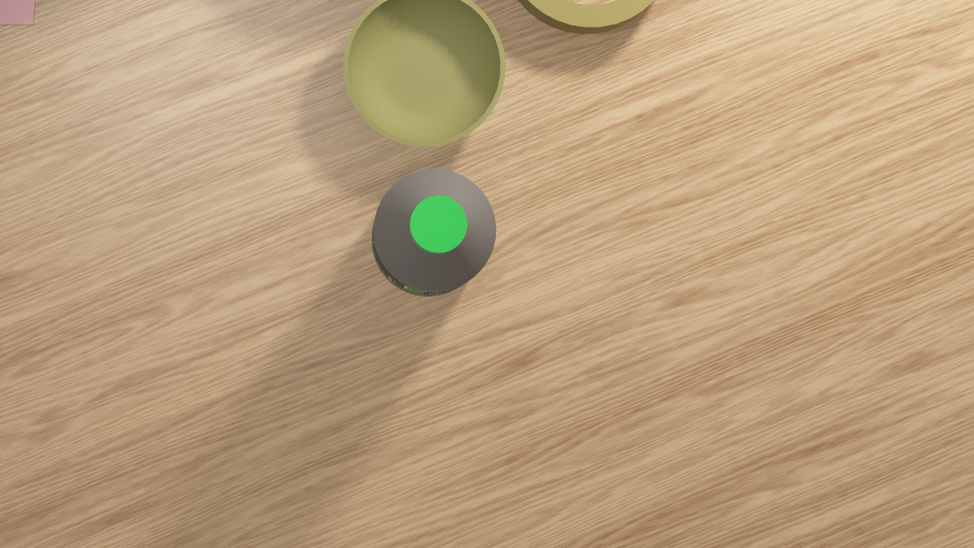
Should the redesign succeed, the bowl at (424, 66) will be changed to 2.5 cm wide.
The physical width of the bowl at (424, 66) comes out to 9.6 cm.
